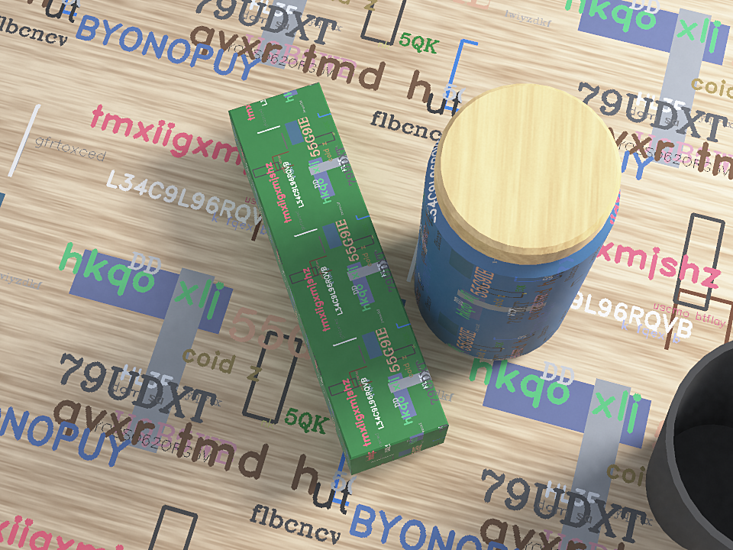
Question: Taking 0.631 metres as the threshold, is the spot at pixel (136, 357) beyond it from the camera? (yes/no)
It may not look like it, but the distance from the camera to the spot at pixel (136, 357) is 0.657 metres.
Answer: yes

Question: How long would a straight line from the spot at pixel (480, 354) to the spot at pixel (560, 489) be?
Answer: about 0.079 metres

